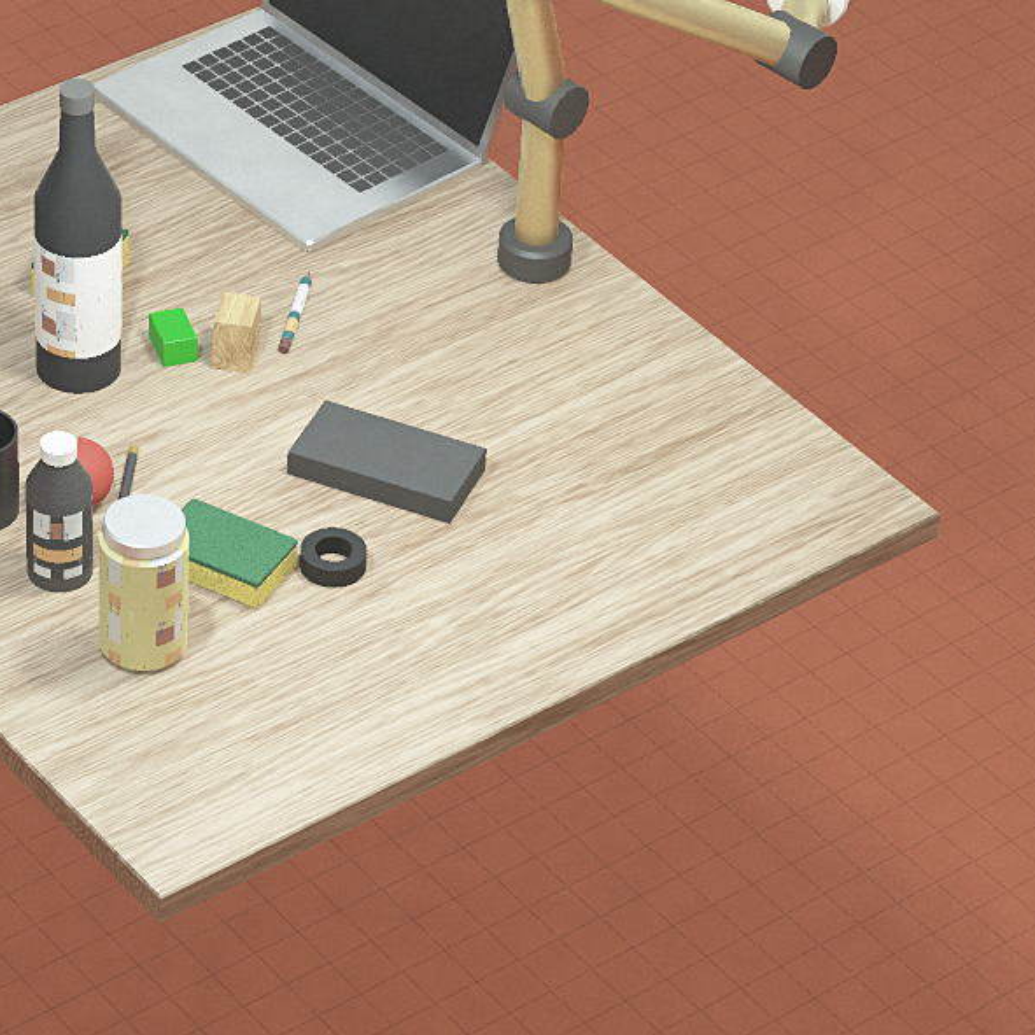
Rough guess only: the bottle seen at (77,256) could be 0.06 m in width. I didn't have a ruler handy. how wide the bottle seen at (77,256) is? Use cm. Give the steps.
Distance from the camera ≈ 389.3 cm
Opposite edges: (34, 236), (119, 236)
Size in pixels = 119 - 34 = 85 px
Focal length ≈ 4500 px
Physical size = distance from the camera · size in pixels / focal length = 389.3 · 85 / 4500 = 7.4 cm
